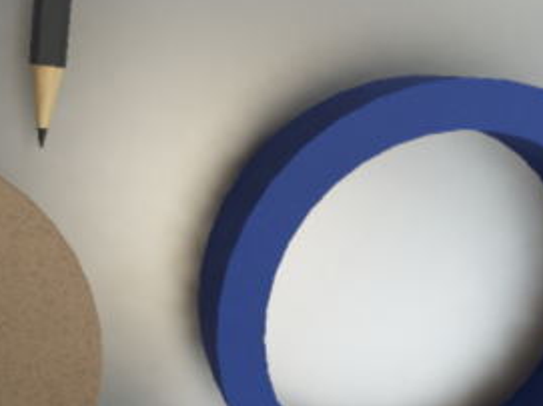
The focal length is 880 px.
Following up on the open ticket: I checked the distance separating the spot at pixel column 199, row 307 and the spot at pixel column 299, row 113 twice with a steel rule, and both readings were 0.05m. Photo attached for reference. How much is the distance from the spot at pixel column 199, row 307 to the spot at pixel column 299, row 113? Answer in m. 0.05
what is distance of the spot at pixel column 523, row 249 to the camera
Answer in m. 0.223
